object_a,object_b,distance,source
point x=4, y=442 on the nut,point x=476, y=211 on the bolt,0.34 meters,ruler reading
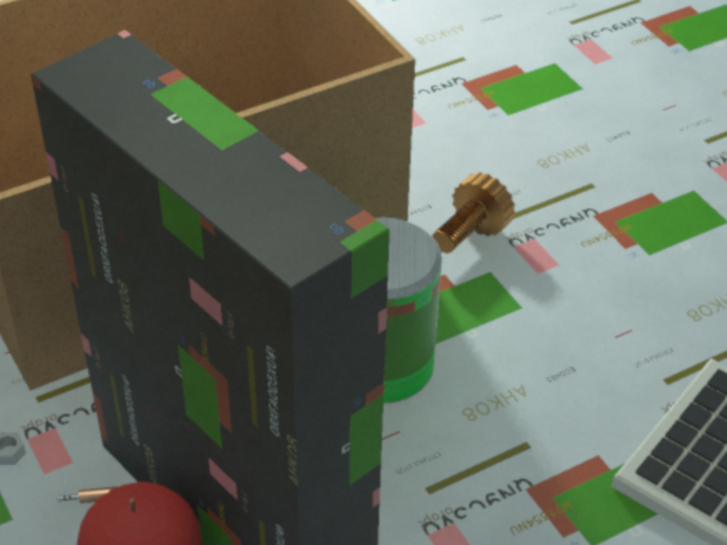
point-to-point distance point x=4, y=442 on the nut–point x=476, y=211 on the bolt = 0.34 meters
